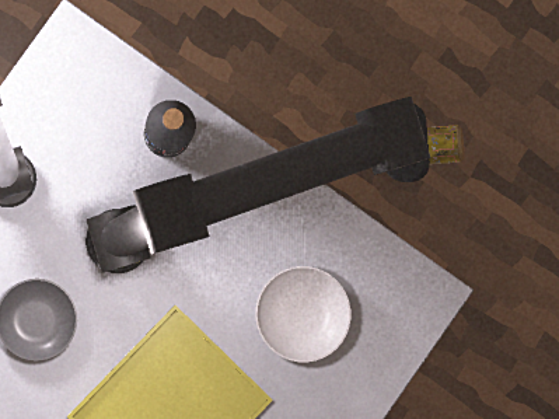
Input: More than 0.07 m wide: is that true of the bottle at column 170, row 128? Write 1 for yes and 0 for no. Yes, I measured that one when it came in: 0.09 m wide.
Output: 1
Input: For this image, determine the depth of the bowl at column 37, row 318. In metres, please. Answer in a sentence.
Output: The z-distance from the camera to the bowl at column 37, row 318 is 4.14 m.
